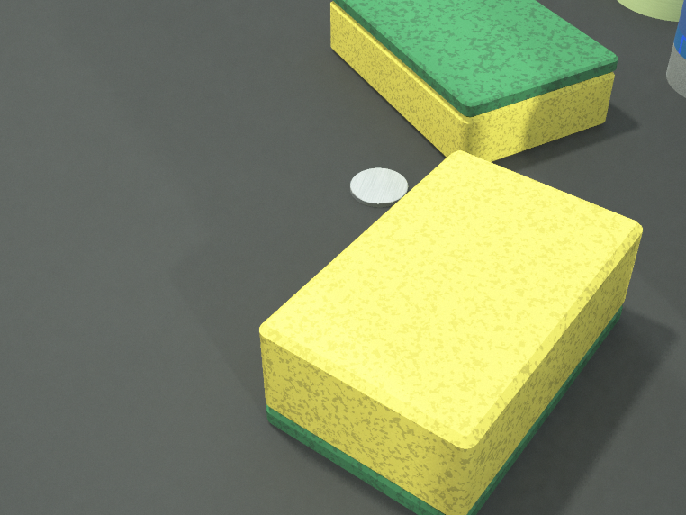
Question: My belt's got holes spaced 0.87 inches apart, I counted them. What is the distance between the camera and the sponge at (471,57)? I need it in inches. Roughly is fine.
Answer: 14 inches

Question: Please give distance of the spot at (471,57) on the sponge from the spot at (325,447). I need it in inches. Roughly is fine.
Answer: 6 inches

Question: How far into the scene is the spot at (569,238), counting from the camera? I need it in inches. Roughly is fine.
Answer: 10 inches

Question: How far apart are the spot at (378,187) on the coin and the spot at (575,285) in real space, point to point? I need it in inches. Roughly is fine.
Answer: 4 inches

